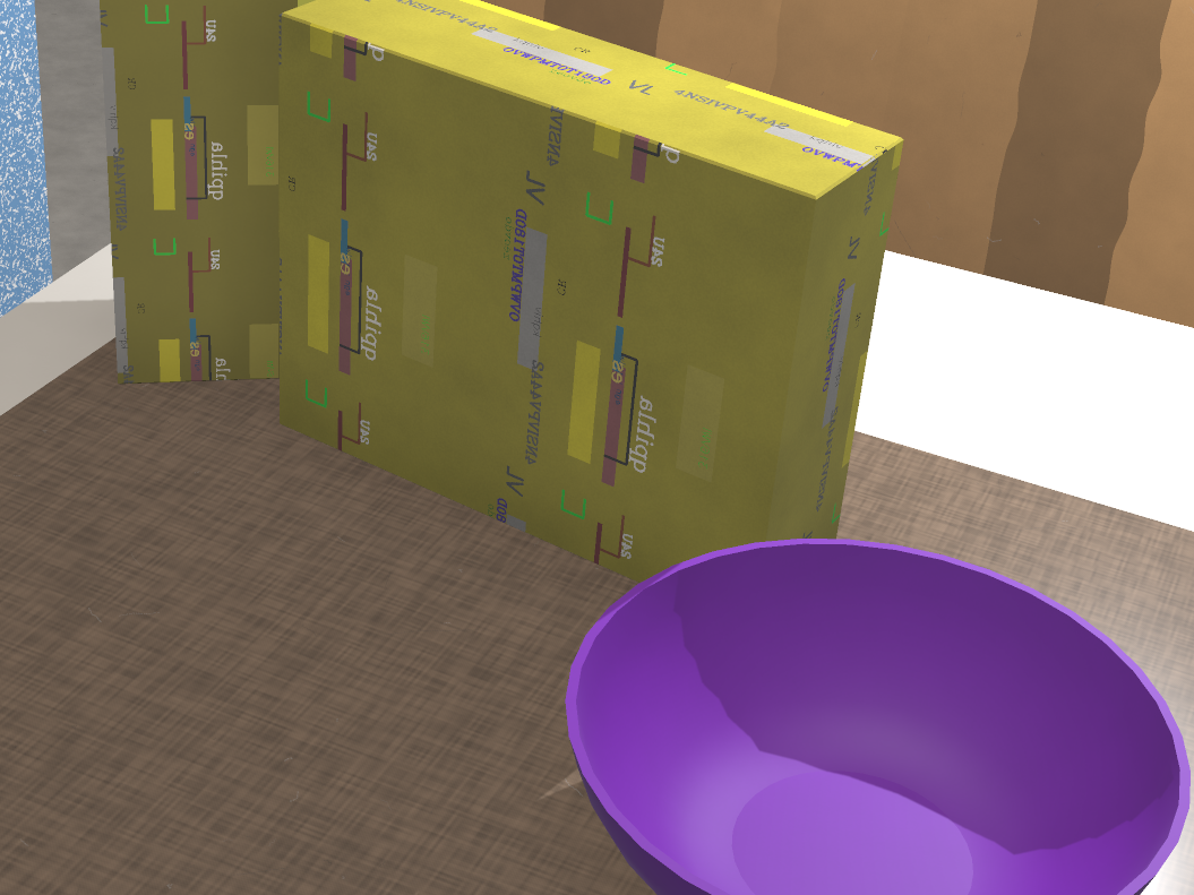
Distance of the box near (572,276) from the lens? 677 mm
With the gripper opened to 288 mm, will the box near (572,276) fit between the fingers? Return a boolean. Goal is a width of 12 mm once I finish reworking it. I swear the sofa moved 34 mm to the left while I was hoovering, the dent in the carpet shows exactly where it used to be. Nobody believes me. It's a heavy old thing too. True
